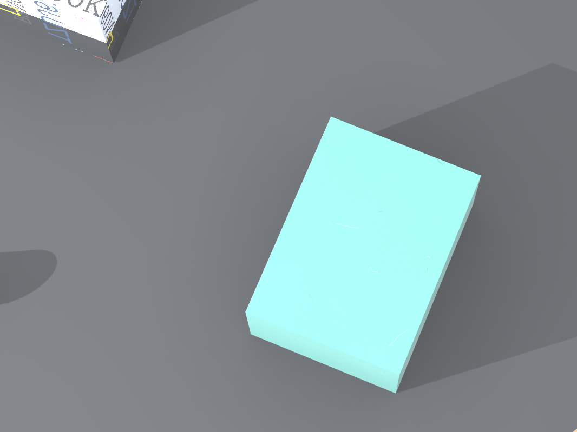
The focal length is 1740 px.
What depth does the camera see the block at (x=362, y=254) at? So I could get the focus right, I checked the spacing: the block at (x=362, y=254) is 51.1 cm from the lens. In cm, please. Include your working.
Distance ≈ 51.1 cm, as given
So the depth is 51.1 cm.
